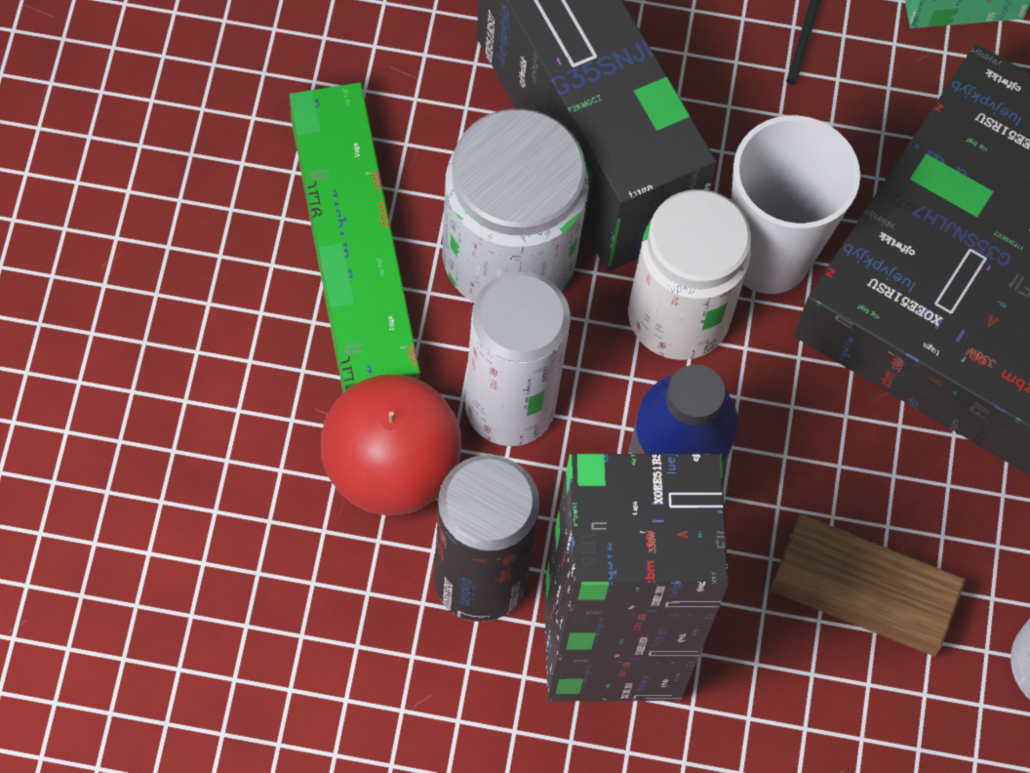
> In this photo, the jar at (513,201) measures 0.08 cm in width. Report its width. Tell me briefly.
About 0.08 m, going by the photo. Is 0.08 cm a typo?
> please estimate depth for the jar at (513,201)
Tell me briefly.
Depth: 1.41 m.
